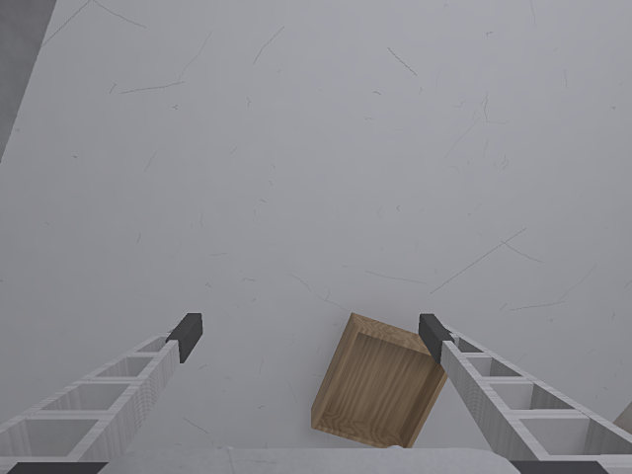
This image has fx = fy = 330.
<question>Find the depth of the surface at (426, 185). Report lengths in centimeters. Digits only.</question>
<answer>25.5</answer>
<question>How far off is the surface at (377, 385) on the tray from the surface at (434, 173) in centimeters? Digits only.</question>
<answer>18.5</answer>
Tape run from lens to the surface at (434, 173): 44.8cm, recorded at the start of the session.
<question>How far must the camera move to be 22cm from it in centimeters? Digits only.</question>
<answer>22.8</answer>
